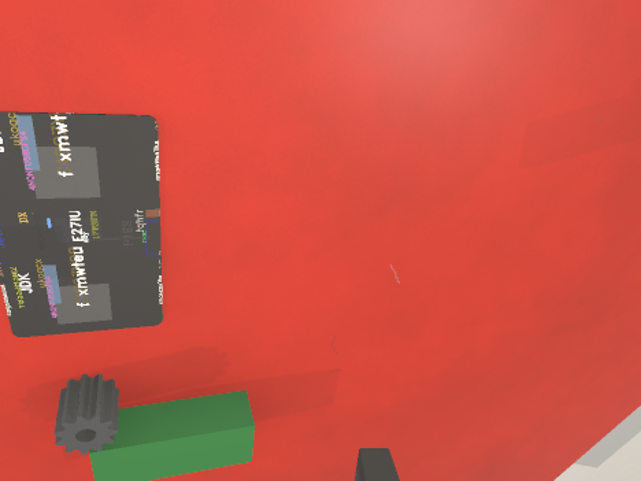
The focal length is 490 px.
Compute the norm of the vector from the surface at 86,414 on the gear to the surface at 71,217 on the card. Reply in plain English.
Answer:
Roughly 7.9 cm in a straight line.
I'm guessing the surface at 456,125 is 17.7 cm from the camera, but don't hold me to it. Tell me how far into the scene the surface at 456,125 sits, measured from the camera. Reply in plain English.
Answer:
I'd say 18.4 cm.
